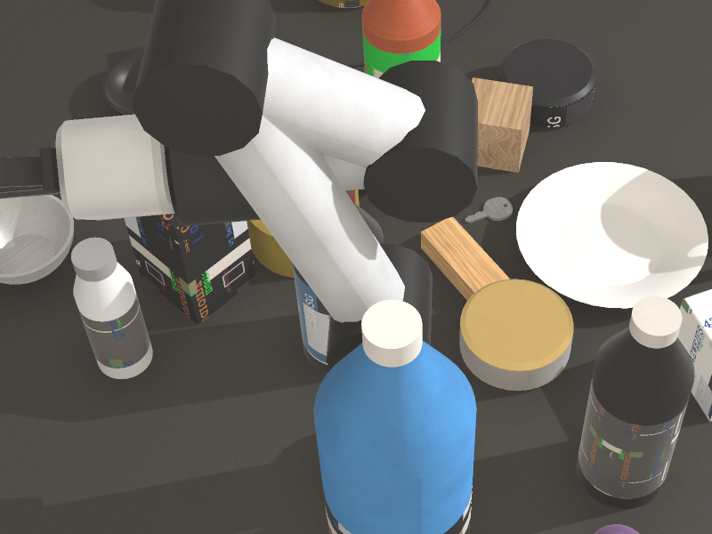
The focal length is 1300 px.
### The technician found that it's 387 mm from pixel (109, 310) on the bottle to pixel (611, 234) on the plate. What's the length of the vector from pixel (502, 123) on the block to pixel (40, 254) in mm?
374 mm

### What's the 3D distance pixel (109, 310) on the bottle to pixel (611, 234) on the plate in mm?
387 mm

